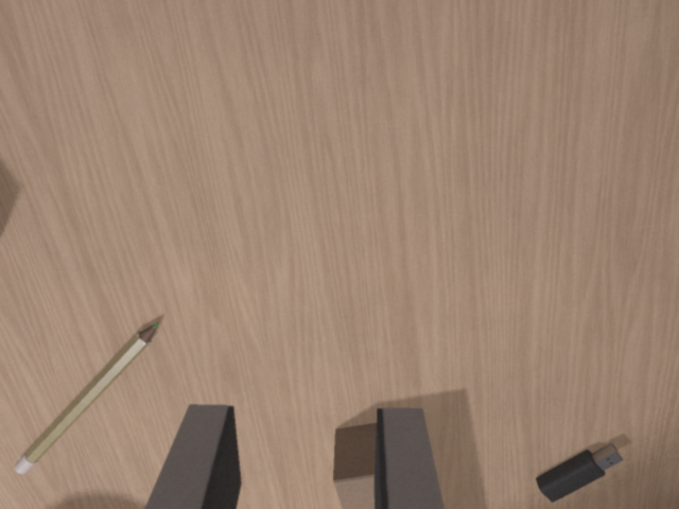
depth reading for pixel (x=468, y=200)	26.3 centimetres
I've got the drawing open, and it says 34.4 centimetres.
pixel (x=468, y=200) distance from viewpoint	34.4 centimetres
